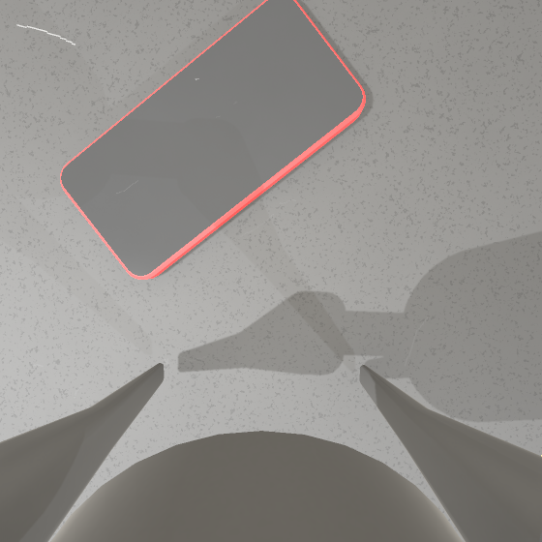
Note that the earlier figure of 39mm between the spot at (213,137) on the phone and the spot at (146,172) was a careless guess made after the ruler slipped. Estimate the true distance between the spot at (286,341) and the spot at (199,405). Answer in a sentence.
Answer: A string stretched from the spot at (286,341) to the spot at (199,405) would measure 63mm.
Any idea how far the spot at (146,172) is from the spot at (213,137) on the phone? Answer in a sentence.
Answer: The straight-line distance between the spot at (213,137) on the phone and the spot at (146,172) is 40mm.
